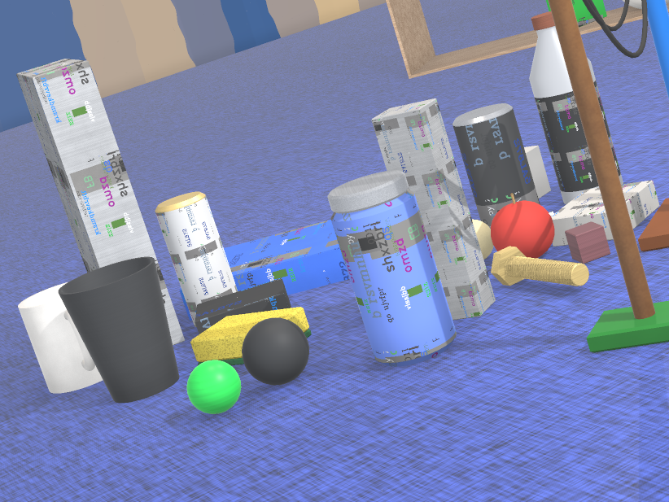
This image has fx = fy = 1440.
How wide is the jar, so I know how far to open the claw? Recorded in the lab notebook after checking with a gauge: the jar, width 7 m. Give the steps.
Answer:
7 m can't be right, so I'll go by the picture.
Depth ≈ 116.4 cm
Edge pixels: (351, 282), (433, 256)
Size in pixels = sqrt((433 - 351)^2 + (282 - 256)^2) = 86 px
True size = depth * size in pixels / focal length = 116.4 * 86 / 1440 = 7.0 cm
